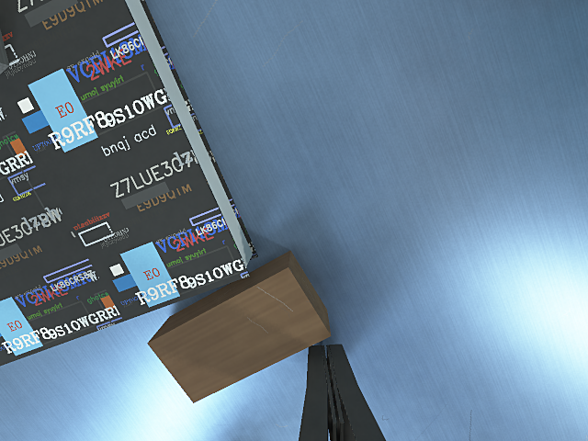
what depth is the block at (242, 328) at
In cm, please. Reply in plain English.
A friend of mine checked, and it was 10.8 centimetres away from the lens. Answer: The answer is 10.8 centimetres.
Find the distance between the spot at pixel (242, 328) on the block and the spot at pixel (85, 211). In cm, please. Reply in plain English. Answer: 6.8 centimetres
